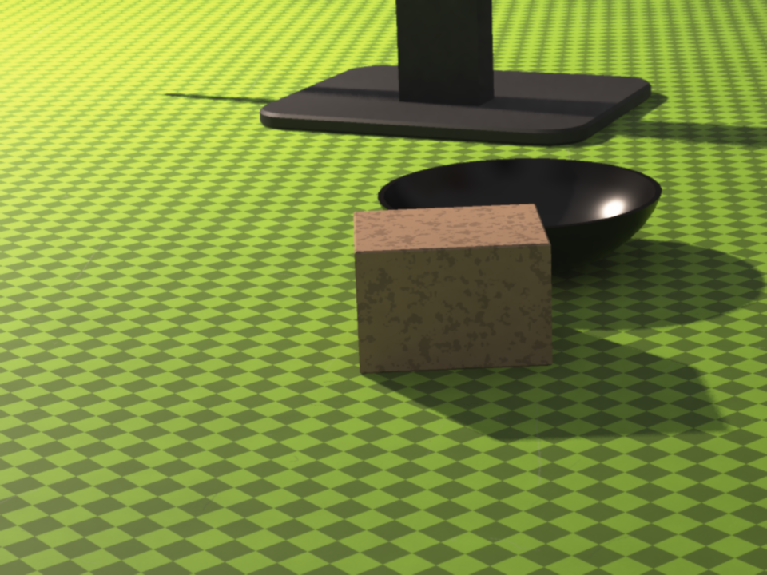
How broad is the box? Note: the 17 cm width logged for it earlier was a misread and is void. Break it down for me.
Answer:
Distance: about 73.6 cm
Endpoints: (356, 292), (550, 284)
Size in the image = sqrt((550 - 356)^2 + (292 - 284)^2) = 194 px
Focal length: about 1890 px
True size = distance * size in the image / focal length = 73.6 * 194 / 1890 = 7.6 cm
